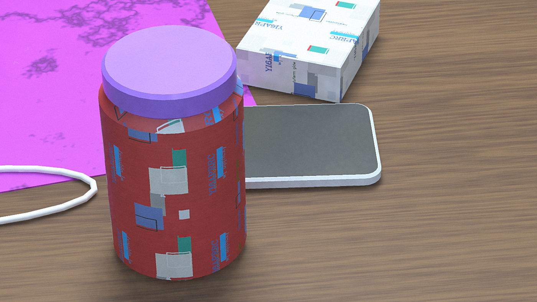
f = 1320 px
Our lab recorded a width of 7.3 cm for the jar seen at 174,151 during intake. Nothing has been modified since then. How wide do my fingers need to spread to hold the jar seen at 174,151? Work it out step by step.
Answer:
True span = 7.3 cm (given)
No estimate is needed, so the answer is 7.3 cm.
